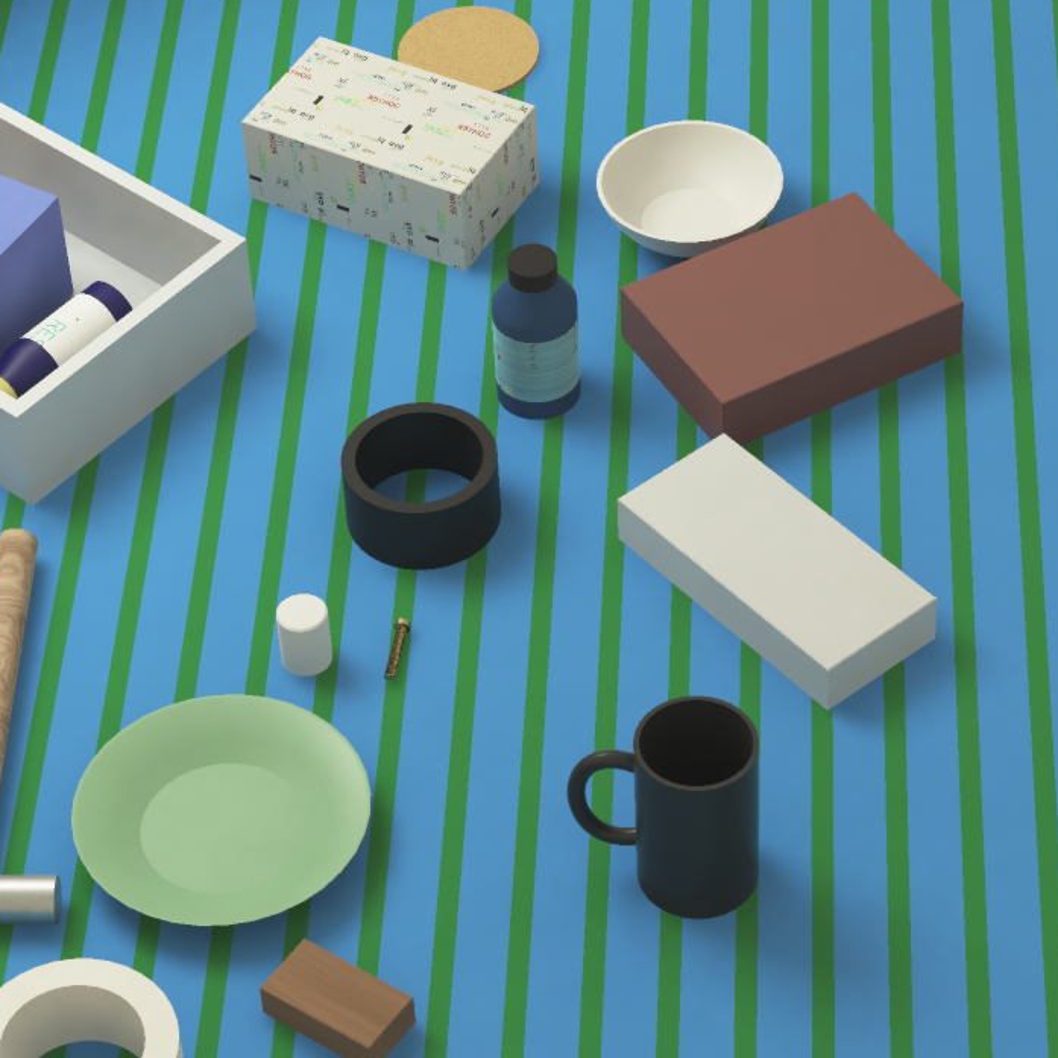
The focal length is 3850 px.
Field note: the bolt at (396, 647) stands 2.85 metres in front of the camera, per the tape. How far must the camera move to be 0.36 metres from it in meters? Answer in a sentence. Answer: That comes to 2.49 metres.
